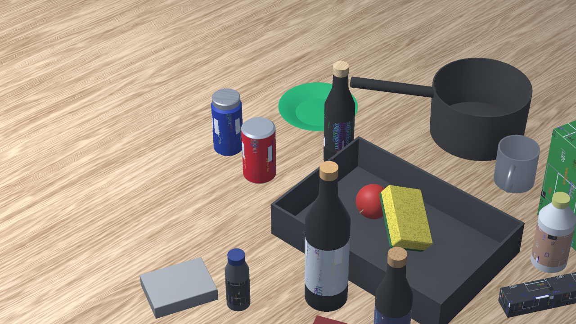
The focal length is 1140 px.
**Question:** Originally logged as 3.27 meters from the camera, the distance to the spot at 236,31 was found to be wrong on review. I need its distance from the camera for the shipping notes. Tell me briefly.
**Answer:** Approximately 2.65 meters.

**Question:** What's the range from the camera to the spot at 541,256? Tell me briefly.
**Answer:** About 2.04 meters.

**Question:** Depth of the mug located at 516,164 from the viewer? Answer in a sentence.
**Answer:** The camera is 2.17 meters from the mug located at 516,164.

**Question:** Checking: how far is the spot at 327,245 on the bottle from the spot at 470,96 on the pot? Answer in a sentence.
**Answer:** That's roughly 0.69 meters.

